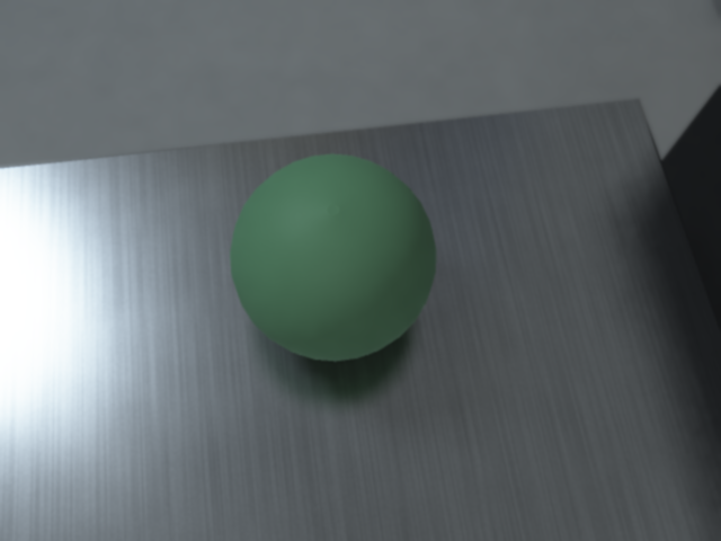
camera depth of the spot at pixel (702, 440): 21.6 centimetres
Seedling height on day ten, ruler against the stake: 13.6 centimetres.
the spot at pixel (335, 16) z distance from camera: 142.7 centimetres
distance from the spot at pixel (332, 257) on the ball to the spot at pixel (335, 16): 134.4 centimetres
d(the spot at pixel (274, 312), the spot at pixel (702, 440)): 13.2 centimetres
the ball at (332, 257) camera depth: 17.6 centimetres
